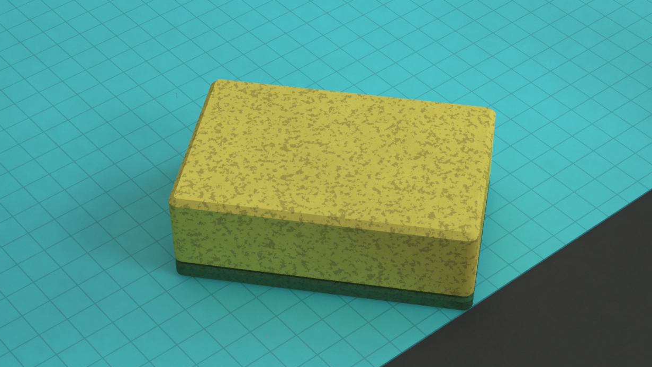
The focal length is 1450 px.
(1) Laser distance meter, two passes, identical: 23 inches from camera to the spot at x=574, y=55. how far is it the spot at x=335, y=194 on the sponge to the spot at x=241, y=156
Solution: Around 1.4 inches.
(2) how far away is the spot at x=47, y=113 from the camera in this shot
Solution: Around 22.1 inches.
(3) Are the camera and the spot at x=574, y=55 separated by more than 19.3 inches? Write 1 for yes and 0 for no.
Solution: 1
